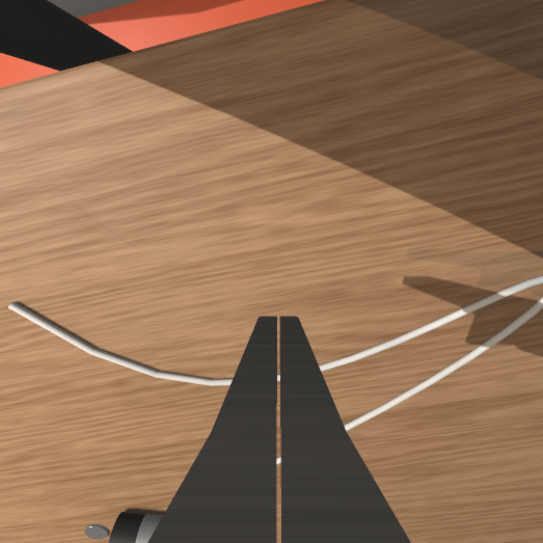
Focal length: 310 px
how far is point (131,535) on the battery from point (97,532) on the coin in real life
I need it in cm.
6.7 centimeters.
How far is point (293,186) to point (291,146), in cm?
2.2 centimeters.
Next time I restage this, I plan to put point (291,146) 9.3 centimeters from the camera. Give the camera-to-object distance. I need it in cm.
17.6 centimeters.
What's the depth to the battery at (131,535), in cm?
28.7 centimeters.
